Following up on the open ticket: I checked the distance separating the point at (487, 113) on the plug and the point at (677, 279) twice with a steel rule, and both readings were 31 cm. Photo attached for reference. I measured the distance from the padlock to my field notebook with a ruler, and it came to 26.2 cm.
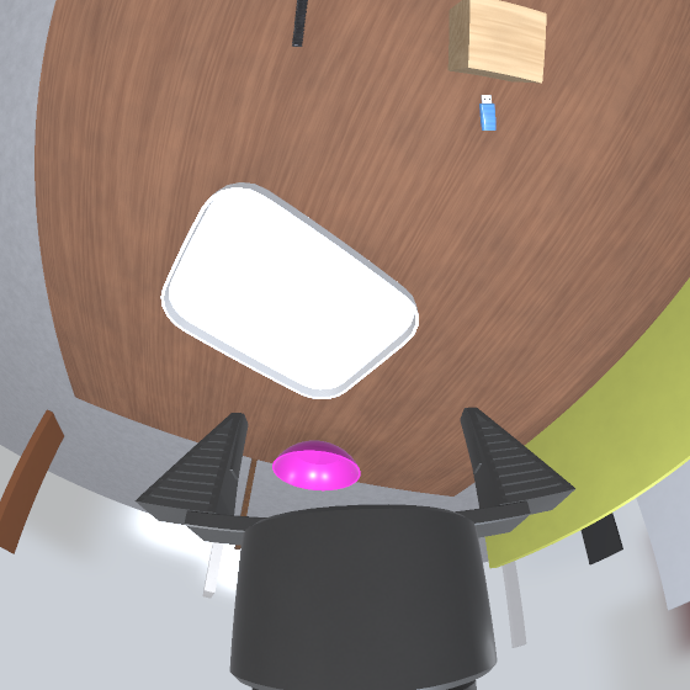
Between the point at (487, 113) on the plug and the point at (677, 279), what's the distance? 31 cm
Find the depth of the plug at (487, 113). Depth: 19.4 cm.
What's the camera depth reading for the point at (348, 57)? That's 17.7 cm.
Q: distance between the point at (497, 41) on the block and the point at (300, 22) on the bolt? Straight line: 12.2 cm.
